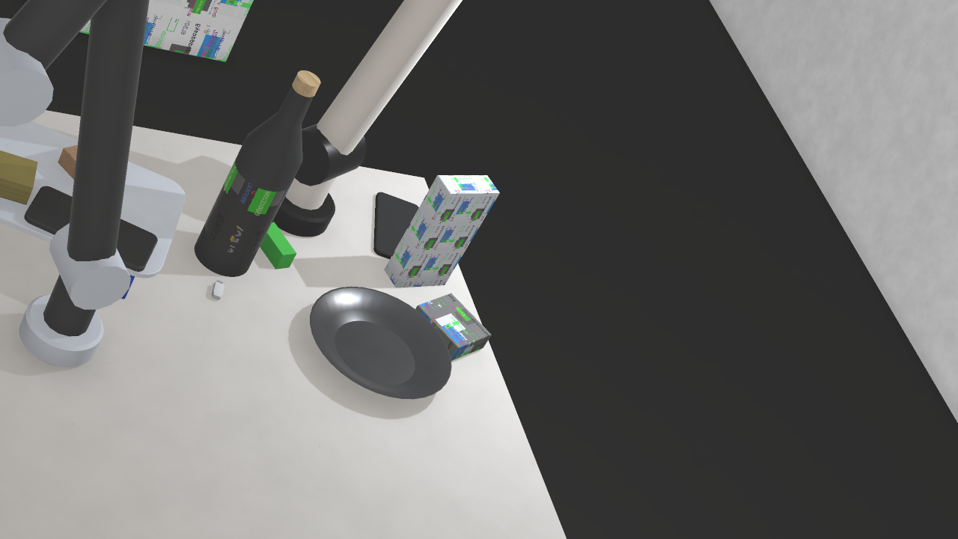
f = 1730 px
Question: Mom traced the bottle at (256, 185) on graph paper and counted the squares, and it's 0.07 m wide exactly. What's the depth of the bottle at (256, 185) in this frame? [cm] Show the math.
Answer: True span ≈ 7.0 cm (given)
Endpoints: (236, 159), (290, 185)
Span in the image = √((290 - 236)² + (185 - 159)²) = 60 px
Depth = focal length · true span / span in the image = 1730 · 7.0 / 60 = 201.8 cm
